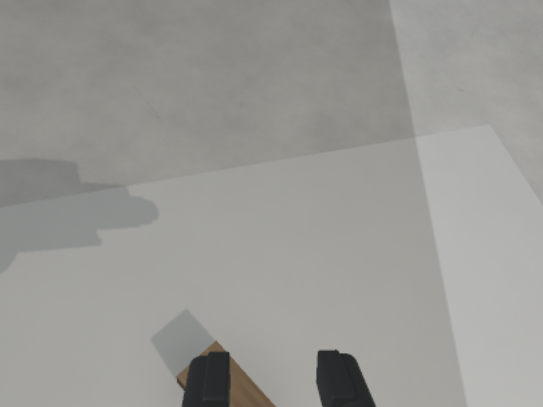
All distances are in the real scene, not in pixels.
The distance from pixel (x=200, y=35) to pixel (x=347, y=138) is 154 mm.
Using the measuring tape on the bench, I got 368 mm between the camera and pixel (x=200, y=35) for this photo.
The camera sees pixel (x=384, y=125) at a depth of 355 mm.
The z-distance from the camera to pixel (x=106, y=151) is 292 mm.
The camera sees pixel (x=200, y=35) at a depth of 368 mm.
